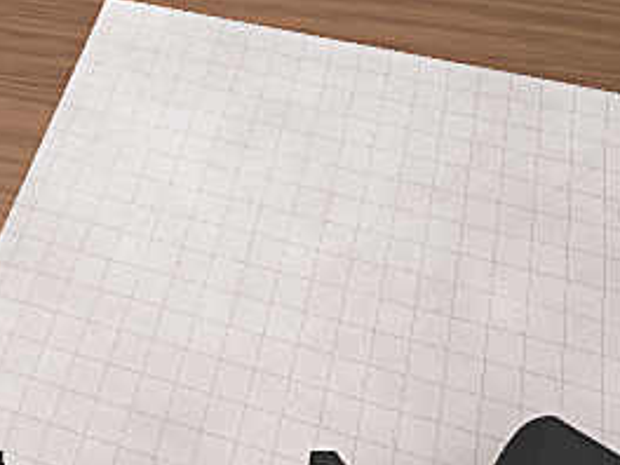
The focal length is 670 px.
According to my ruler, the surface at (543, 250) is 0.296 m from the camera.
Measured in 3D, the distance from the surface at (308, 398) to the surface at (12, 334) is 0.118 m.
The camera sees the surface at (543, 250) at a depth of 0.296 m.
